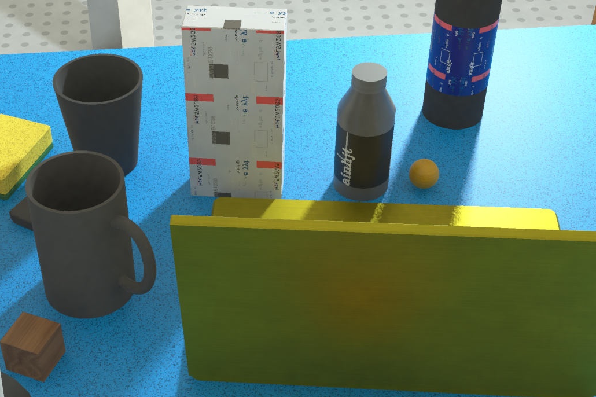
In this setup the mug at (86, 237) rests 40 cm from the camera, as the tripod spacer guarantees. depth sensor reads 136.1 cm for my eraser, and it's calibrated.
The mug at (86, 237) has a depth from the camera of 40 cm.
